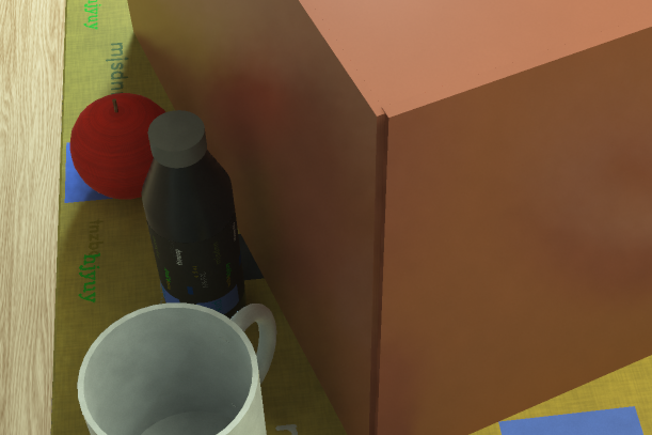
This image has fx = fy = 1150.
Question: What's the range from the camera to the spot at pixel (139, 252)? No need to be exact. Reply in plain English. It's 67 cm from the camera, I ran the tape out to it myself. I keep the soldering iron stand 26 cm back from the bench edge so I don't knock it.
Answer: The camera is separated from the spot at pixel (139, 252) by 67 cm.

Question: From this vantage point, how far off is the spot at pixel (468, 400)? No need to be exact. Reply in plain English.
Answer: The spot at pixel (468, 400) is at a depth of 56 cm.

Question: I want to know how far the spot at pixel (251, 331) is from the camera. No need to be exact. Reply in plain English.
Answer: The distance from the camera to the spot at pixel (251, 331) is 63 cm.

